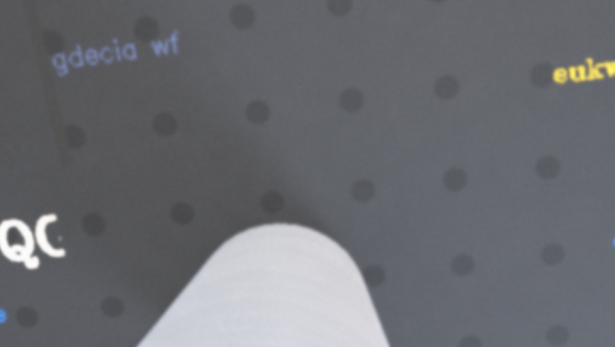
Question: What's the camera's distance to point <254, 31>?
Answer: 198 mm

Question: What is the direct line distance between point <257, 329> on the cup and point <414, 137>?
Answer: 90 mm

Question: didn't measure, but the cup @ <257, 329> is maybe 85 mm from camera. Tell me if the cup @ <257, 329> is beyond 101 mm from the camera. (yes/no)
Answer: yes

